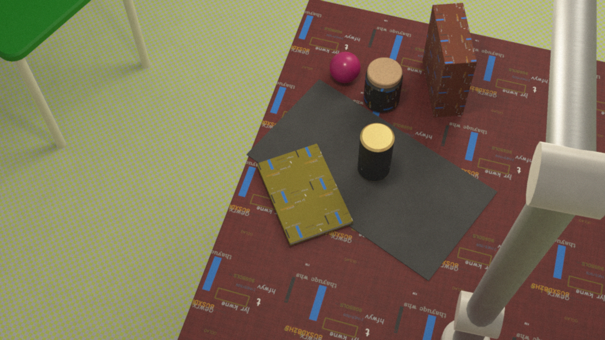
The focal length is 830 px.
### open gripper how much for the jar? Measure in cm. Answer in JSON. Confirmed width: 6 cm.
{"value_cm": 6}

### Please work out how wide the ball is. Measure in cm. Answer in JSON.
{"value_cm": 5}

